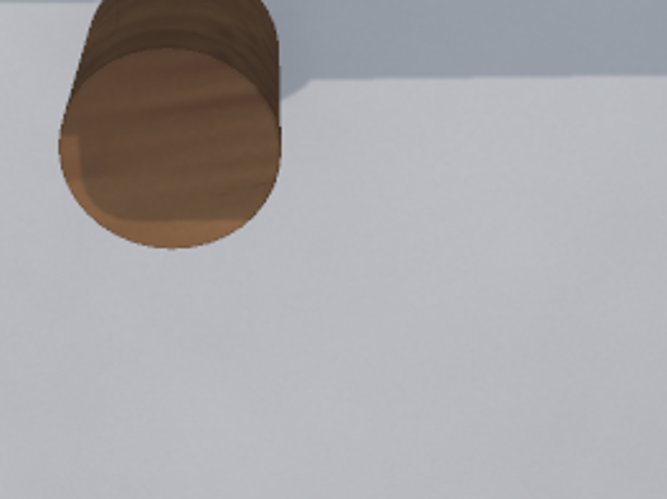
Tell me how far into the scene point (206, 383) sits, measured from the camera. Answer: It's about 0.192m away.
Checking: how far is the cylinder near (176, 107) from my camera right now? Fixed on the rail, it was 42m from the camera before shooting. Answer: About 0.145m, going by the photo. Is 42m a typo?
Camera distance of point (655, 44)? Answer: Point (655, 44) sits about 0.172m away.
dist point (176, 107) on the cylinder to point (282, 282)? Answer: Somewhere around 0.045m.
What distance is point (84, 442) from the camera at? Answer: Roughly 0.196m from the viewpoint.
